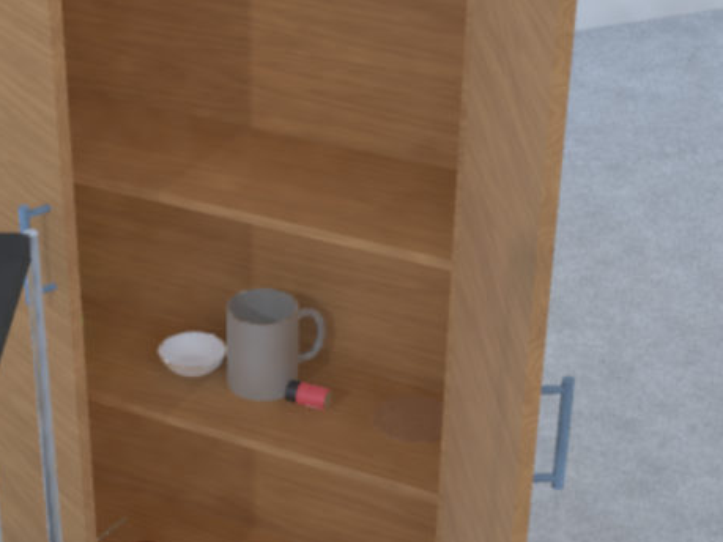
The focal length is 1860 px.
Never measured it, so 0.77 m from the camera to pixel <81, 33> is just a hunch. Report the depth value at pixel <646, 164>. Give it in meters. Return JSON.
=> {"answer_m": 3.44}
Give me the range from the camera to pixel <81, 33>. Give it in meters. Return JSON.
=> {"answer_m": 2.21}
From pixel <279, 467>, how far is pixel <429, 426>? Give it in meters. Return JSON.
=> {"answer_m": 0.3}
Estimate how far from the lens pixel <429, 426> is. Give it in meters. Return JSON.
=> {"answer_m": 2.17}
